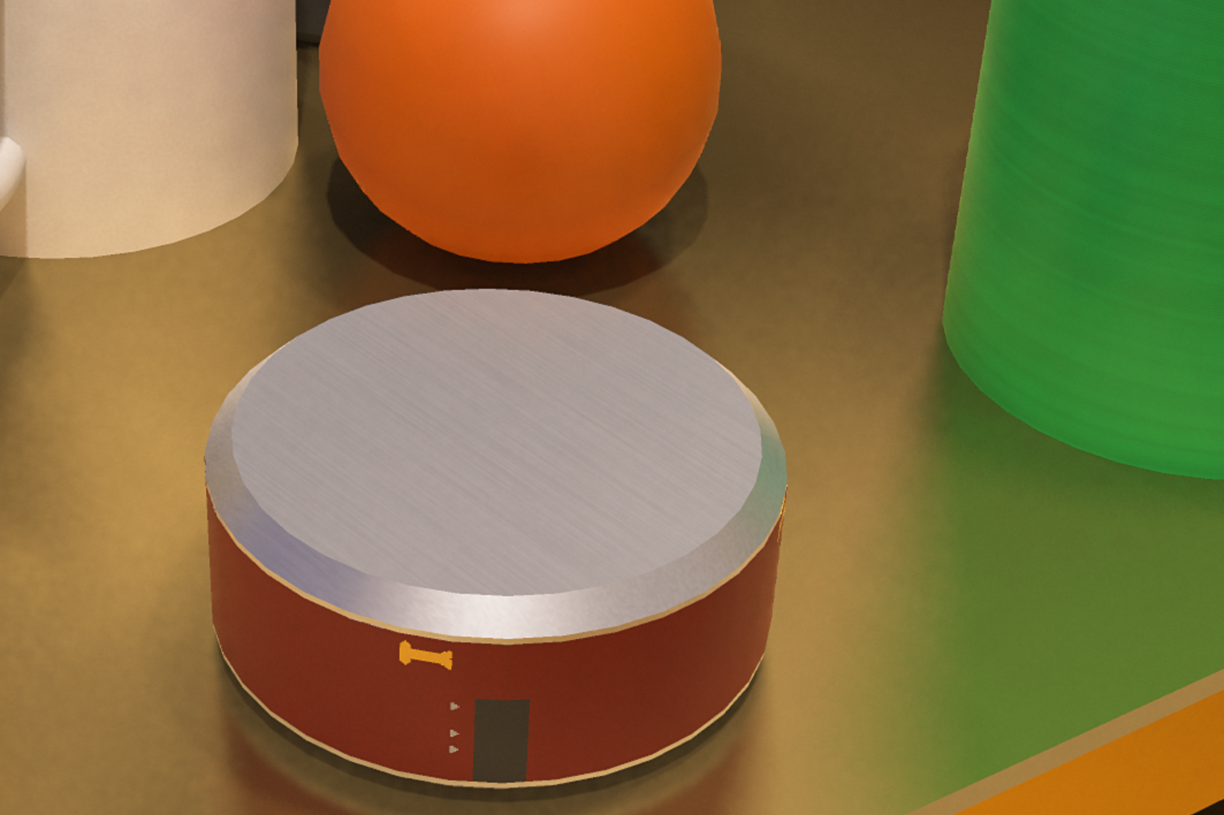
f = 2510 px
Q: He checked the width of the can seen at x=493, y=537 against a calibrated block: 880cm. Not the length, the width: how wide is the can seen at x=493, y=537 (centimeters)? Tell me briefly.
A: About 8.1cm, going by the photo. Is 880cm a typo?
